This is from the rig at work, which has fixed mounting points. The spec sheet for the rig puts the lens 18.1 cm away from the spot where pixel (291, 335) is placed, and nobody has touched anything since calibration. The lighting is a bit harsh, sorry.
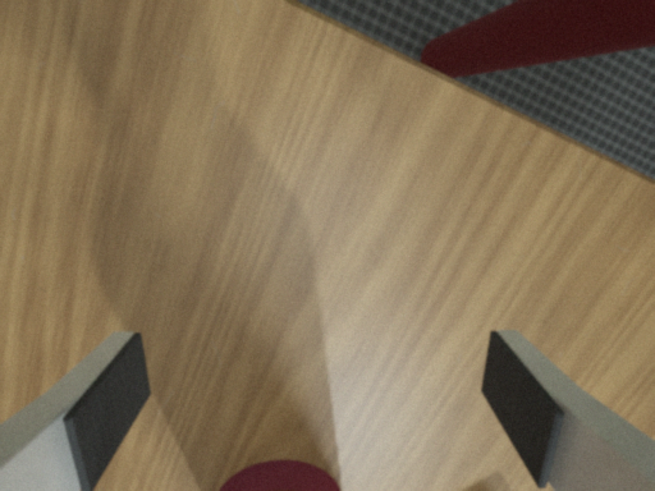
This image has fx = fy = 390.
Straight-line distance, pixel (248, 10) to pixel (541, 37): 55.6 cm.
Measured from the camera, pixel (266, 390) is 19 cm away.
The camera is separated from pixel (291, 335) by 18.1 cm.
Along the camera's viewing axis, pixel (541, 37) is 53.6 cm out.
